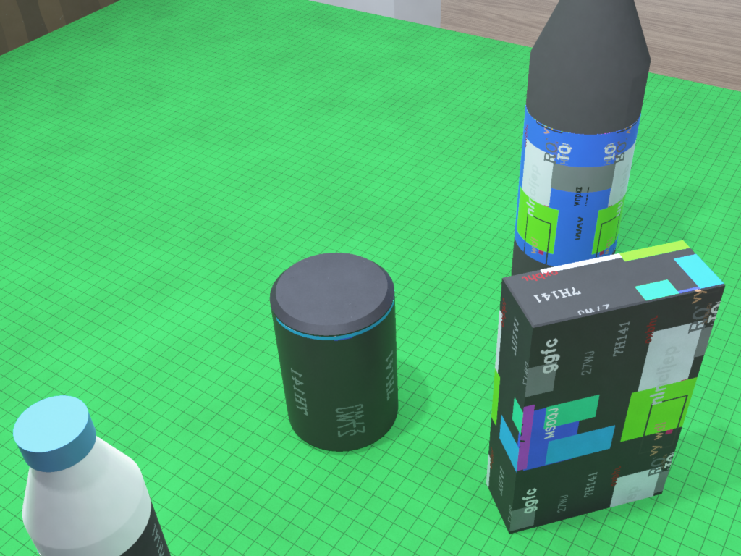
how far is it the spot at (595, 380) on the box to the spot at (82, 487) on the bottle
My estimate is 0.243 m.
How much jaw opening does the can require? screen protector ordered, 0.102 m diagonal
About 0.071 m across.
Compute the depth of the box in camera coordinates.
Looks like 0.407 m.
